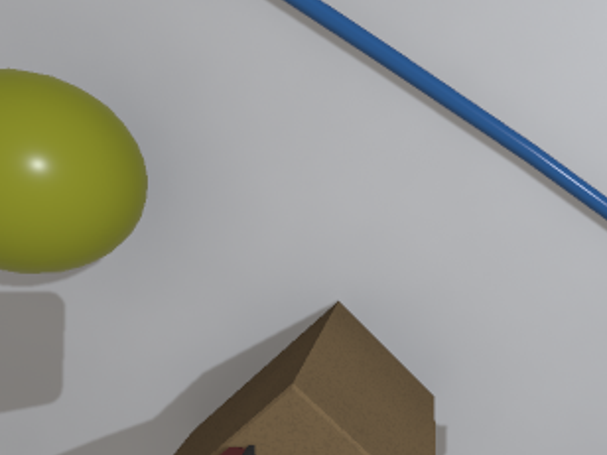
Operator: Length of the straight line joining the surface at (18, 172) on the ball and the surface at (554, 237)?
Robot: 15.5 centimeters
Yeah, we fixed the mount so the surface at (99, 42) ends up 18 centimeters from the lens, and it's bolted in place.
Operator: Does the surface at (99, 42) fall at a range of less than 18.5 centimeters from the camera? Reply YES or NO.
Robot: YES
